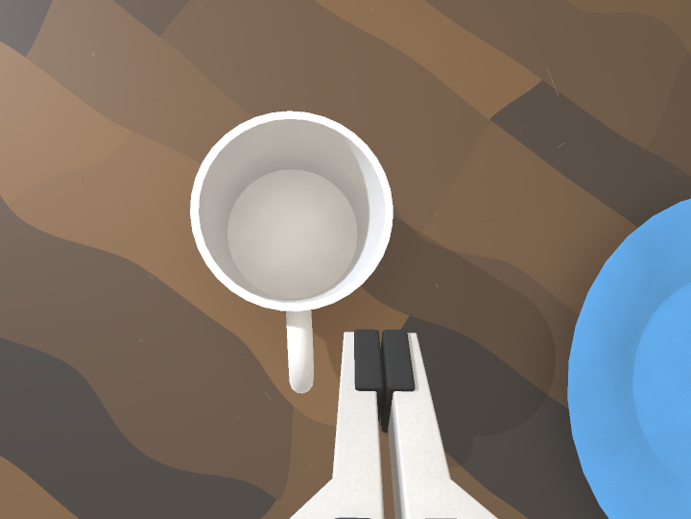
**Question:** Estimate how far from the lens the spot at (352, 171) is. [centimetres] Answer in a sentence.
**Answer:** Relative to the camera, the spot at (352, 171) sits at a depth of 20 centimeters.

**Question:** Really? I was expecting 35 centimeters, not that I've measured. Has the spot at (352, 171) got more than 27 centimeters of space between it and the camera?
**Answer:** No.

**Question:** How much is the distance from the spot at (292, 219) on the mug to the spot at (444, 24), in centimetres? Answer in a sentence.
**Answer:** The segment joining the spot at (292, 219) on the mug and the spot at (444, 24) has a length of 14 centimeters.

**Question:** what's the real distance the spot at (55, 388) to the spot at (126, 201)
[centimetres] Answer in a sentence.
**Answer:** Measured point to point, the spot at (55, 388) and the spot at (126, 201) are 10 centimeters apart.

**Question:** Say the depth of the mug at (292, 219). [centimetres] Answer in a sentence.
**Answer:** The mug at (292, 219) is at a depth of 24 centimeters.

